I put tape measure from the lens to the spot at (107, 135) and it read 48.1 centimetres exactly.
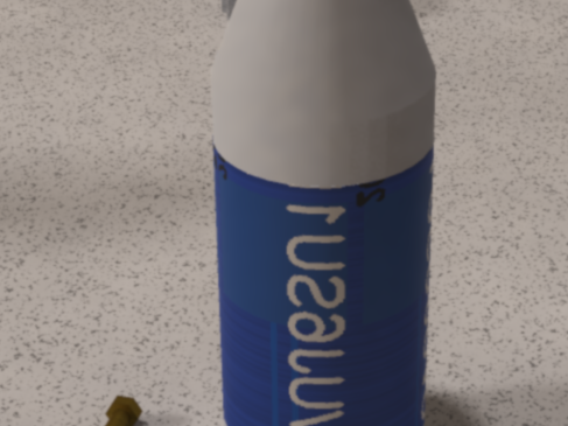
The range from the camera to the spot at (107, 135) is 48.1 centimetres.
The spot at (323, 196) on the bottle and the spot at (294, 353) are 3.5 centimetres apart.
